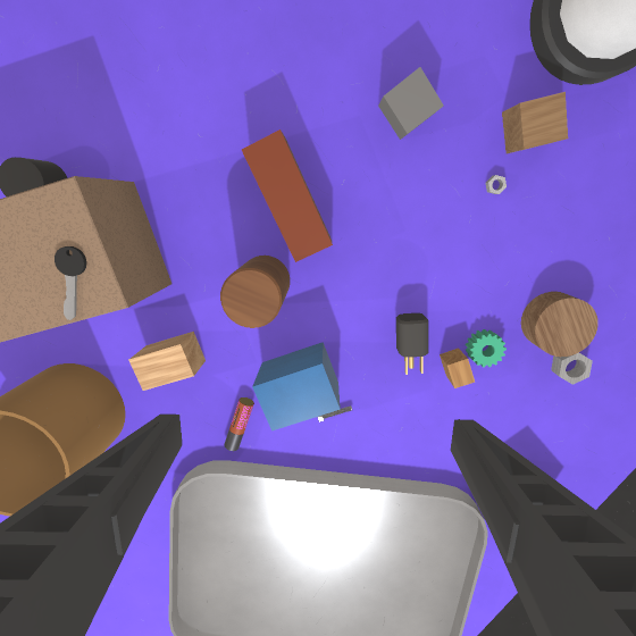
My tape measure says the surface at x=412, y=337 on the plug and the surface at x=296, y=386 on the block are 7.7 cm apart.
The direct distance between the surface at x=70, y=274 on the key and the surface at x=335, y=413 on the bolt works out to 18.1 cm.
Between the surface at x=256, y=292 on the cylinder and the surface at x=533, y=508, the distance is 17 cm.
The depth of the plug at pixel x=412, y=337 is 25.3 cm.
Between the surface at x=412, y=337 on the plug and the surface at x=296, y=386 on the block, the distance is 7.7 cm.
